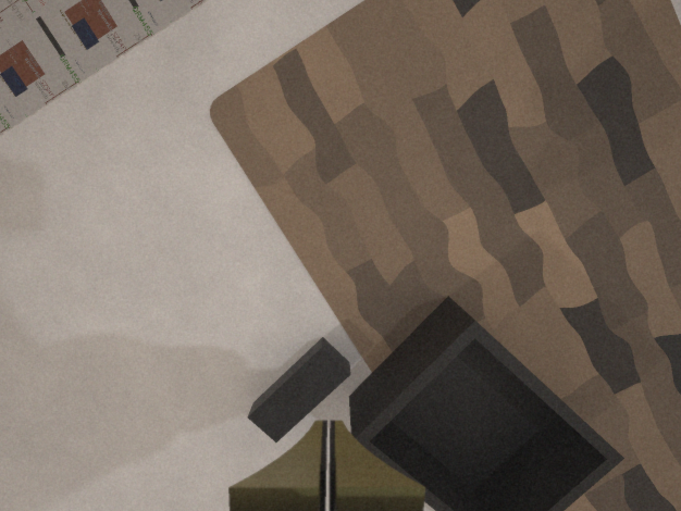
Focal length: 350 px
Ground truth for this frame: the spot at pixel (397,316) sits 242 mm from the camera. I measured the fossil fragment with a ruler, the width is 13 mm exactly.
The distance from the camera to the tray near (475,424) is 253 mm.
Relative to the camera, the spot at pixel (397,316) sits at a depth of 242 mm.
